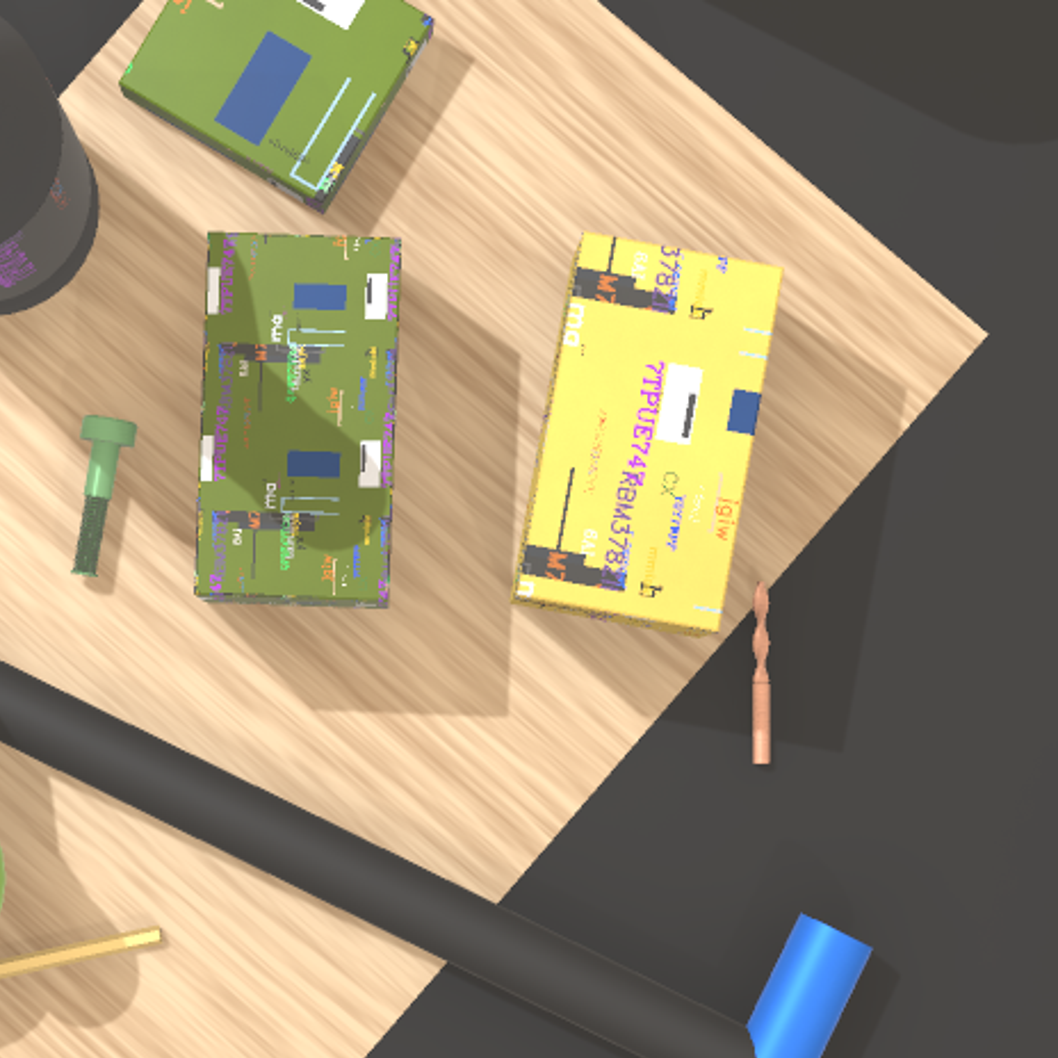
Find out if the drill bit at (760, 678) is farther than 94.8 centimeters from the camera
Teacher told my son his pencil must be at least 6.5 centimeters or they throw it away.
Yes
